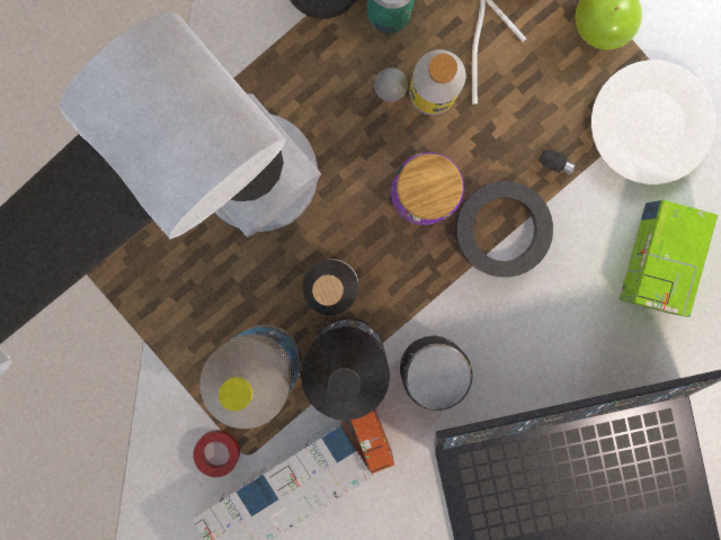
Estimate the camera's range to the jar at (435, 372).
117.4 centimeters
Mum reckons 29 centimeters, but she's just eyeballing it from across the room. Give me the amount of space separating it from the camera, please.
117.4 centimeters
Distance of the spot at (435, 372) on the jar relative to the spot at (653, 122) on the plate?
40.8 centimeters
